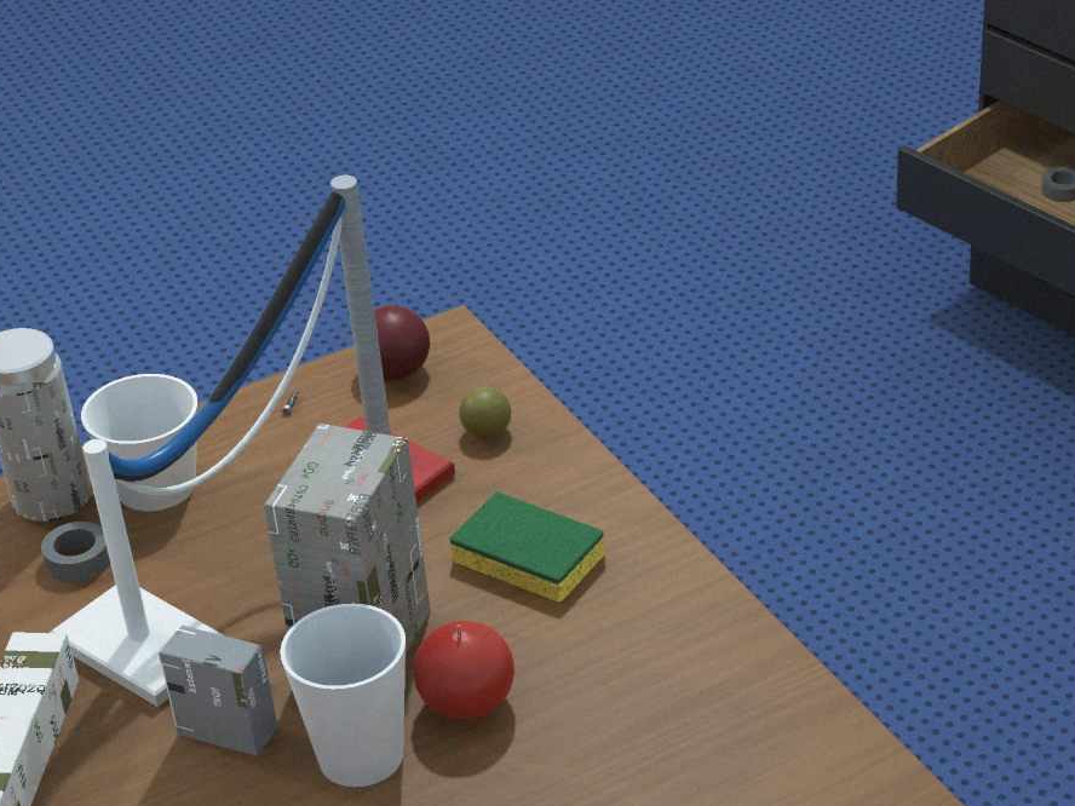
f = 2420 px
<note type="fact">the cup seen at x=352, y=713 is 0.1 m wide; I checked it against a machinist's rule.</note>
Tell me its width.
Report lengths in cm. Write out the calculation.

Physical size = 10.0 cm (from the question)
There's nothing to calculate: the width is 10.0 cm.
